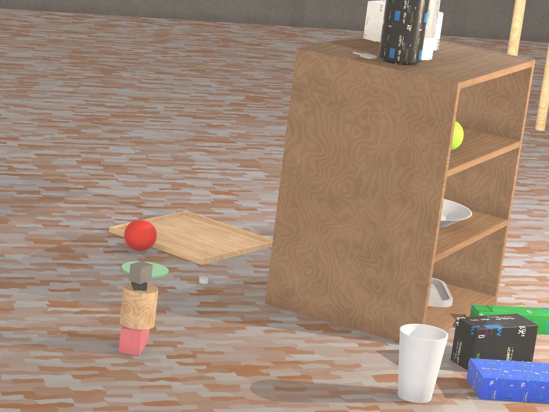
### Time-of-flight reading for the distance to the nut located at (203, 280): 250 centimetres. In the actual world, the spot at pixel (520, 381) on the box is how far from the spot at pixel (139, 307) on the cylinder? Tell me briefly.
It comes to 47 centimetres.

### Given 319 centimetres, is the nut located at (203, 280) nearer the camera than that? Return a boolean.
true

